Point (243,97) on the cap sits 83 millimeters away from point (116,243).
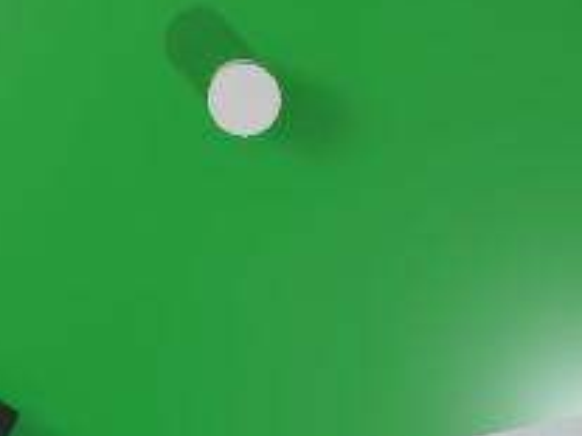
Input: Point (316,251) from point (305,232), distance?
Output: 9 millimeters
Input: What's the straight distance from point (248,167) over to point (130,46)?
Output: 65 millimeters
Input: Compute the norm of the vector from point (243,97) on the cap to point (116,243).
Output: 83 millimeters
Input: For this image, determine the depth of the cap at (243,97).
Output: 404 millimeters
